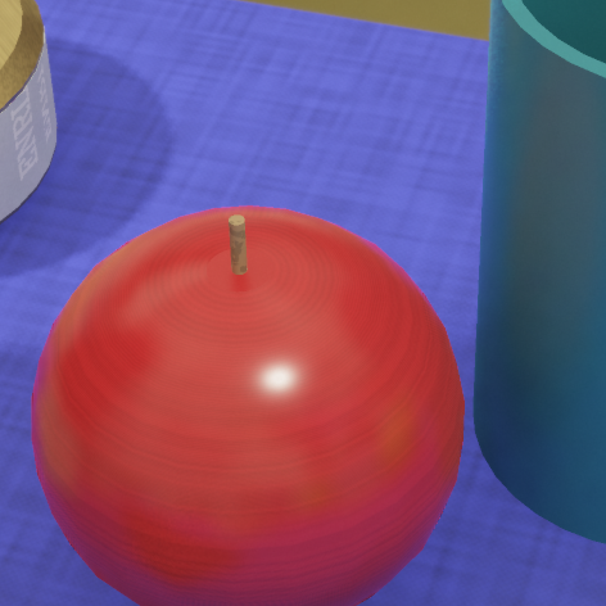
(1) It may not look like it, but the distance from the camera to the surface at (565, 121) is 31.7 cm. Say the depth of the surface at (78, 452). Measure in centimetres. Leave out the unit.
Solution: 32.5
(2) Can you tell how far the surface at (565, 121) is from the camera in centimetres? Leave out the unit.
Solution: 31.7
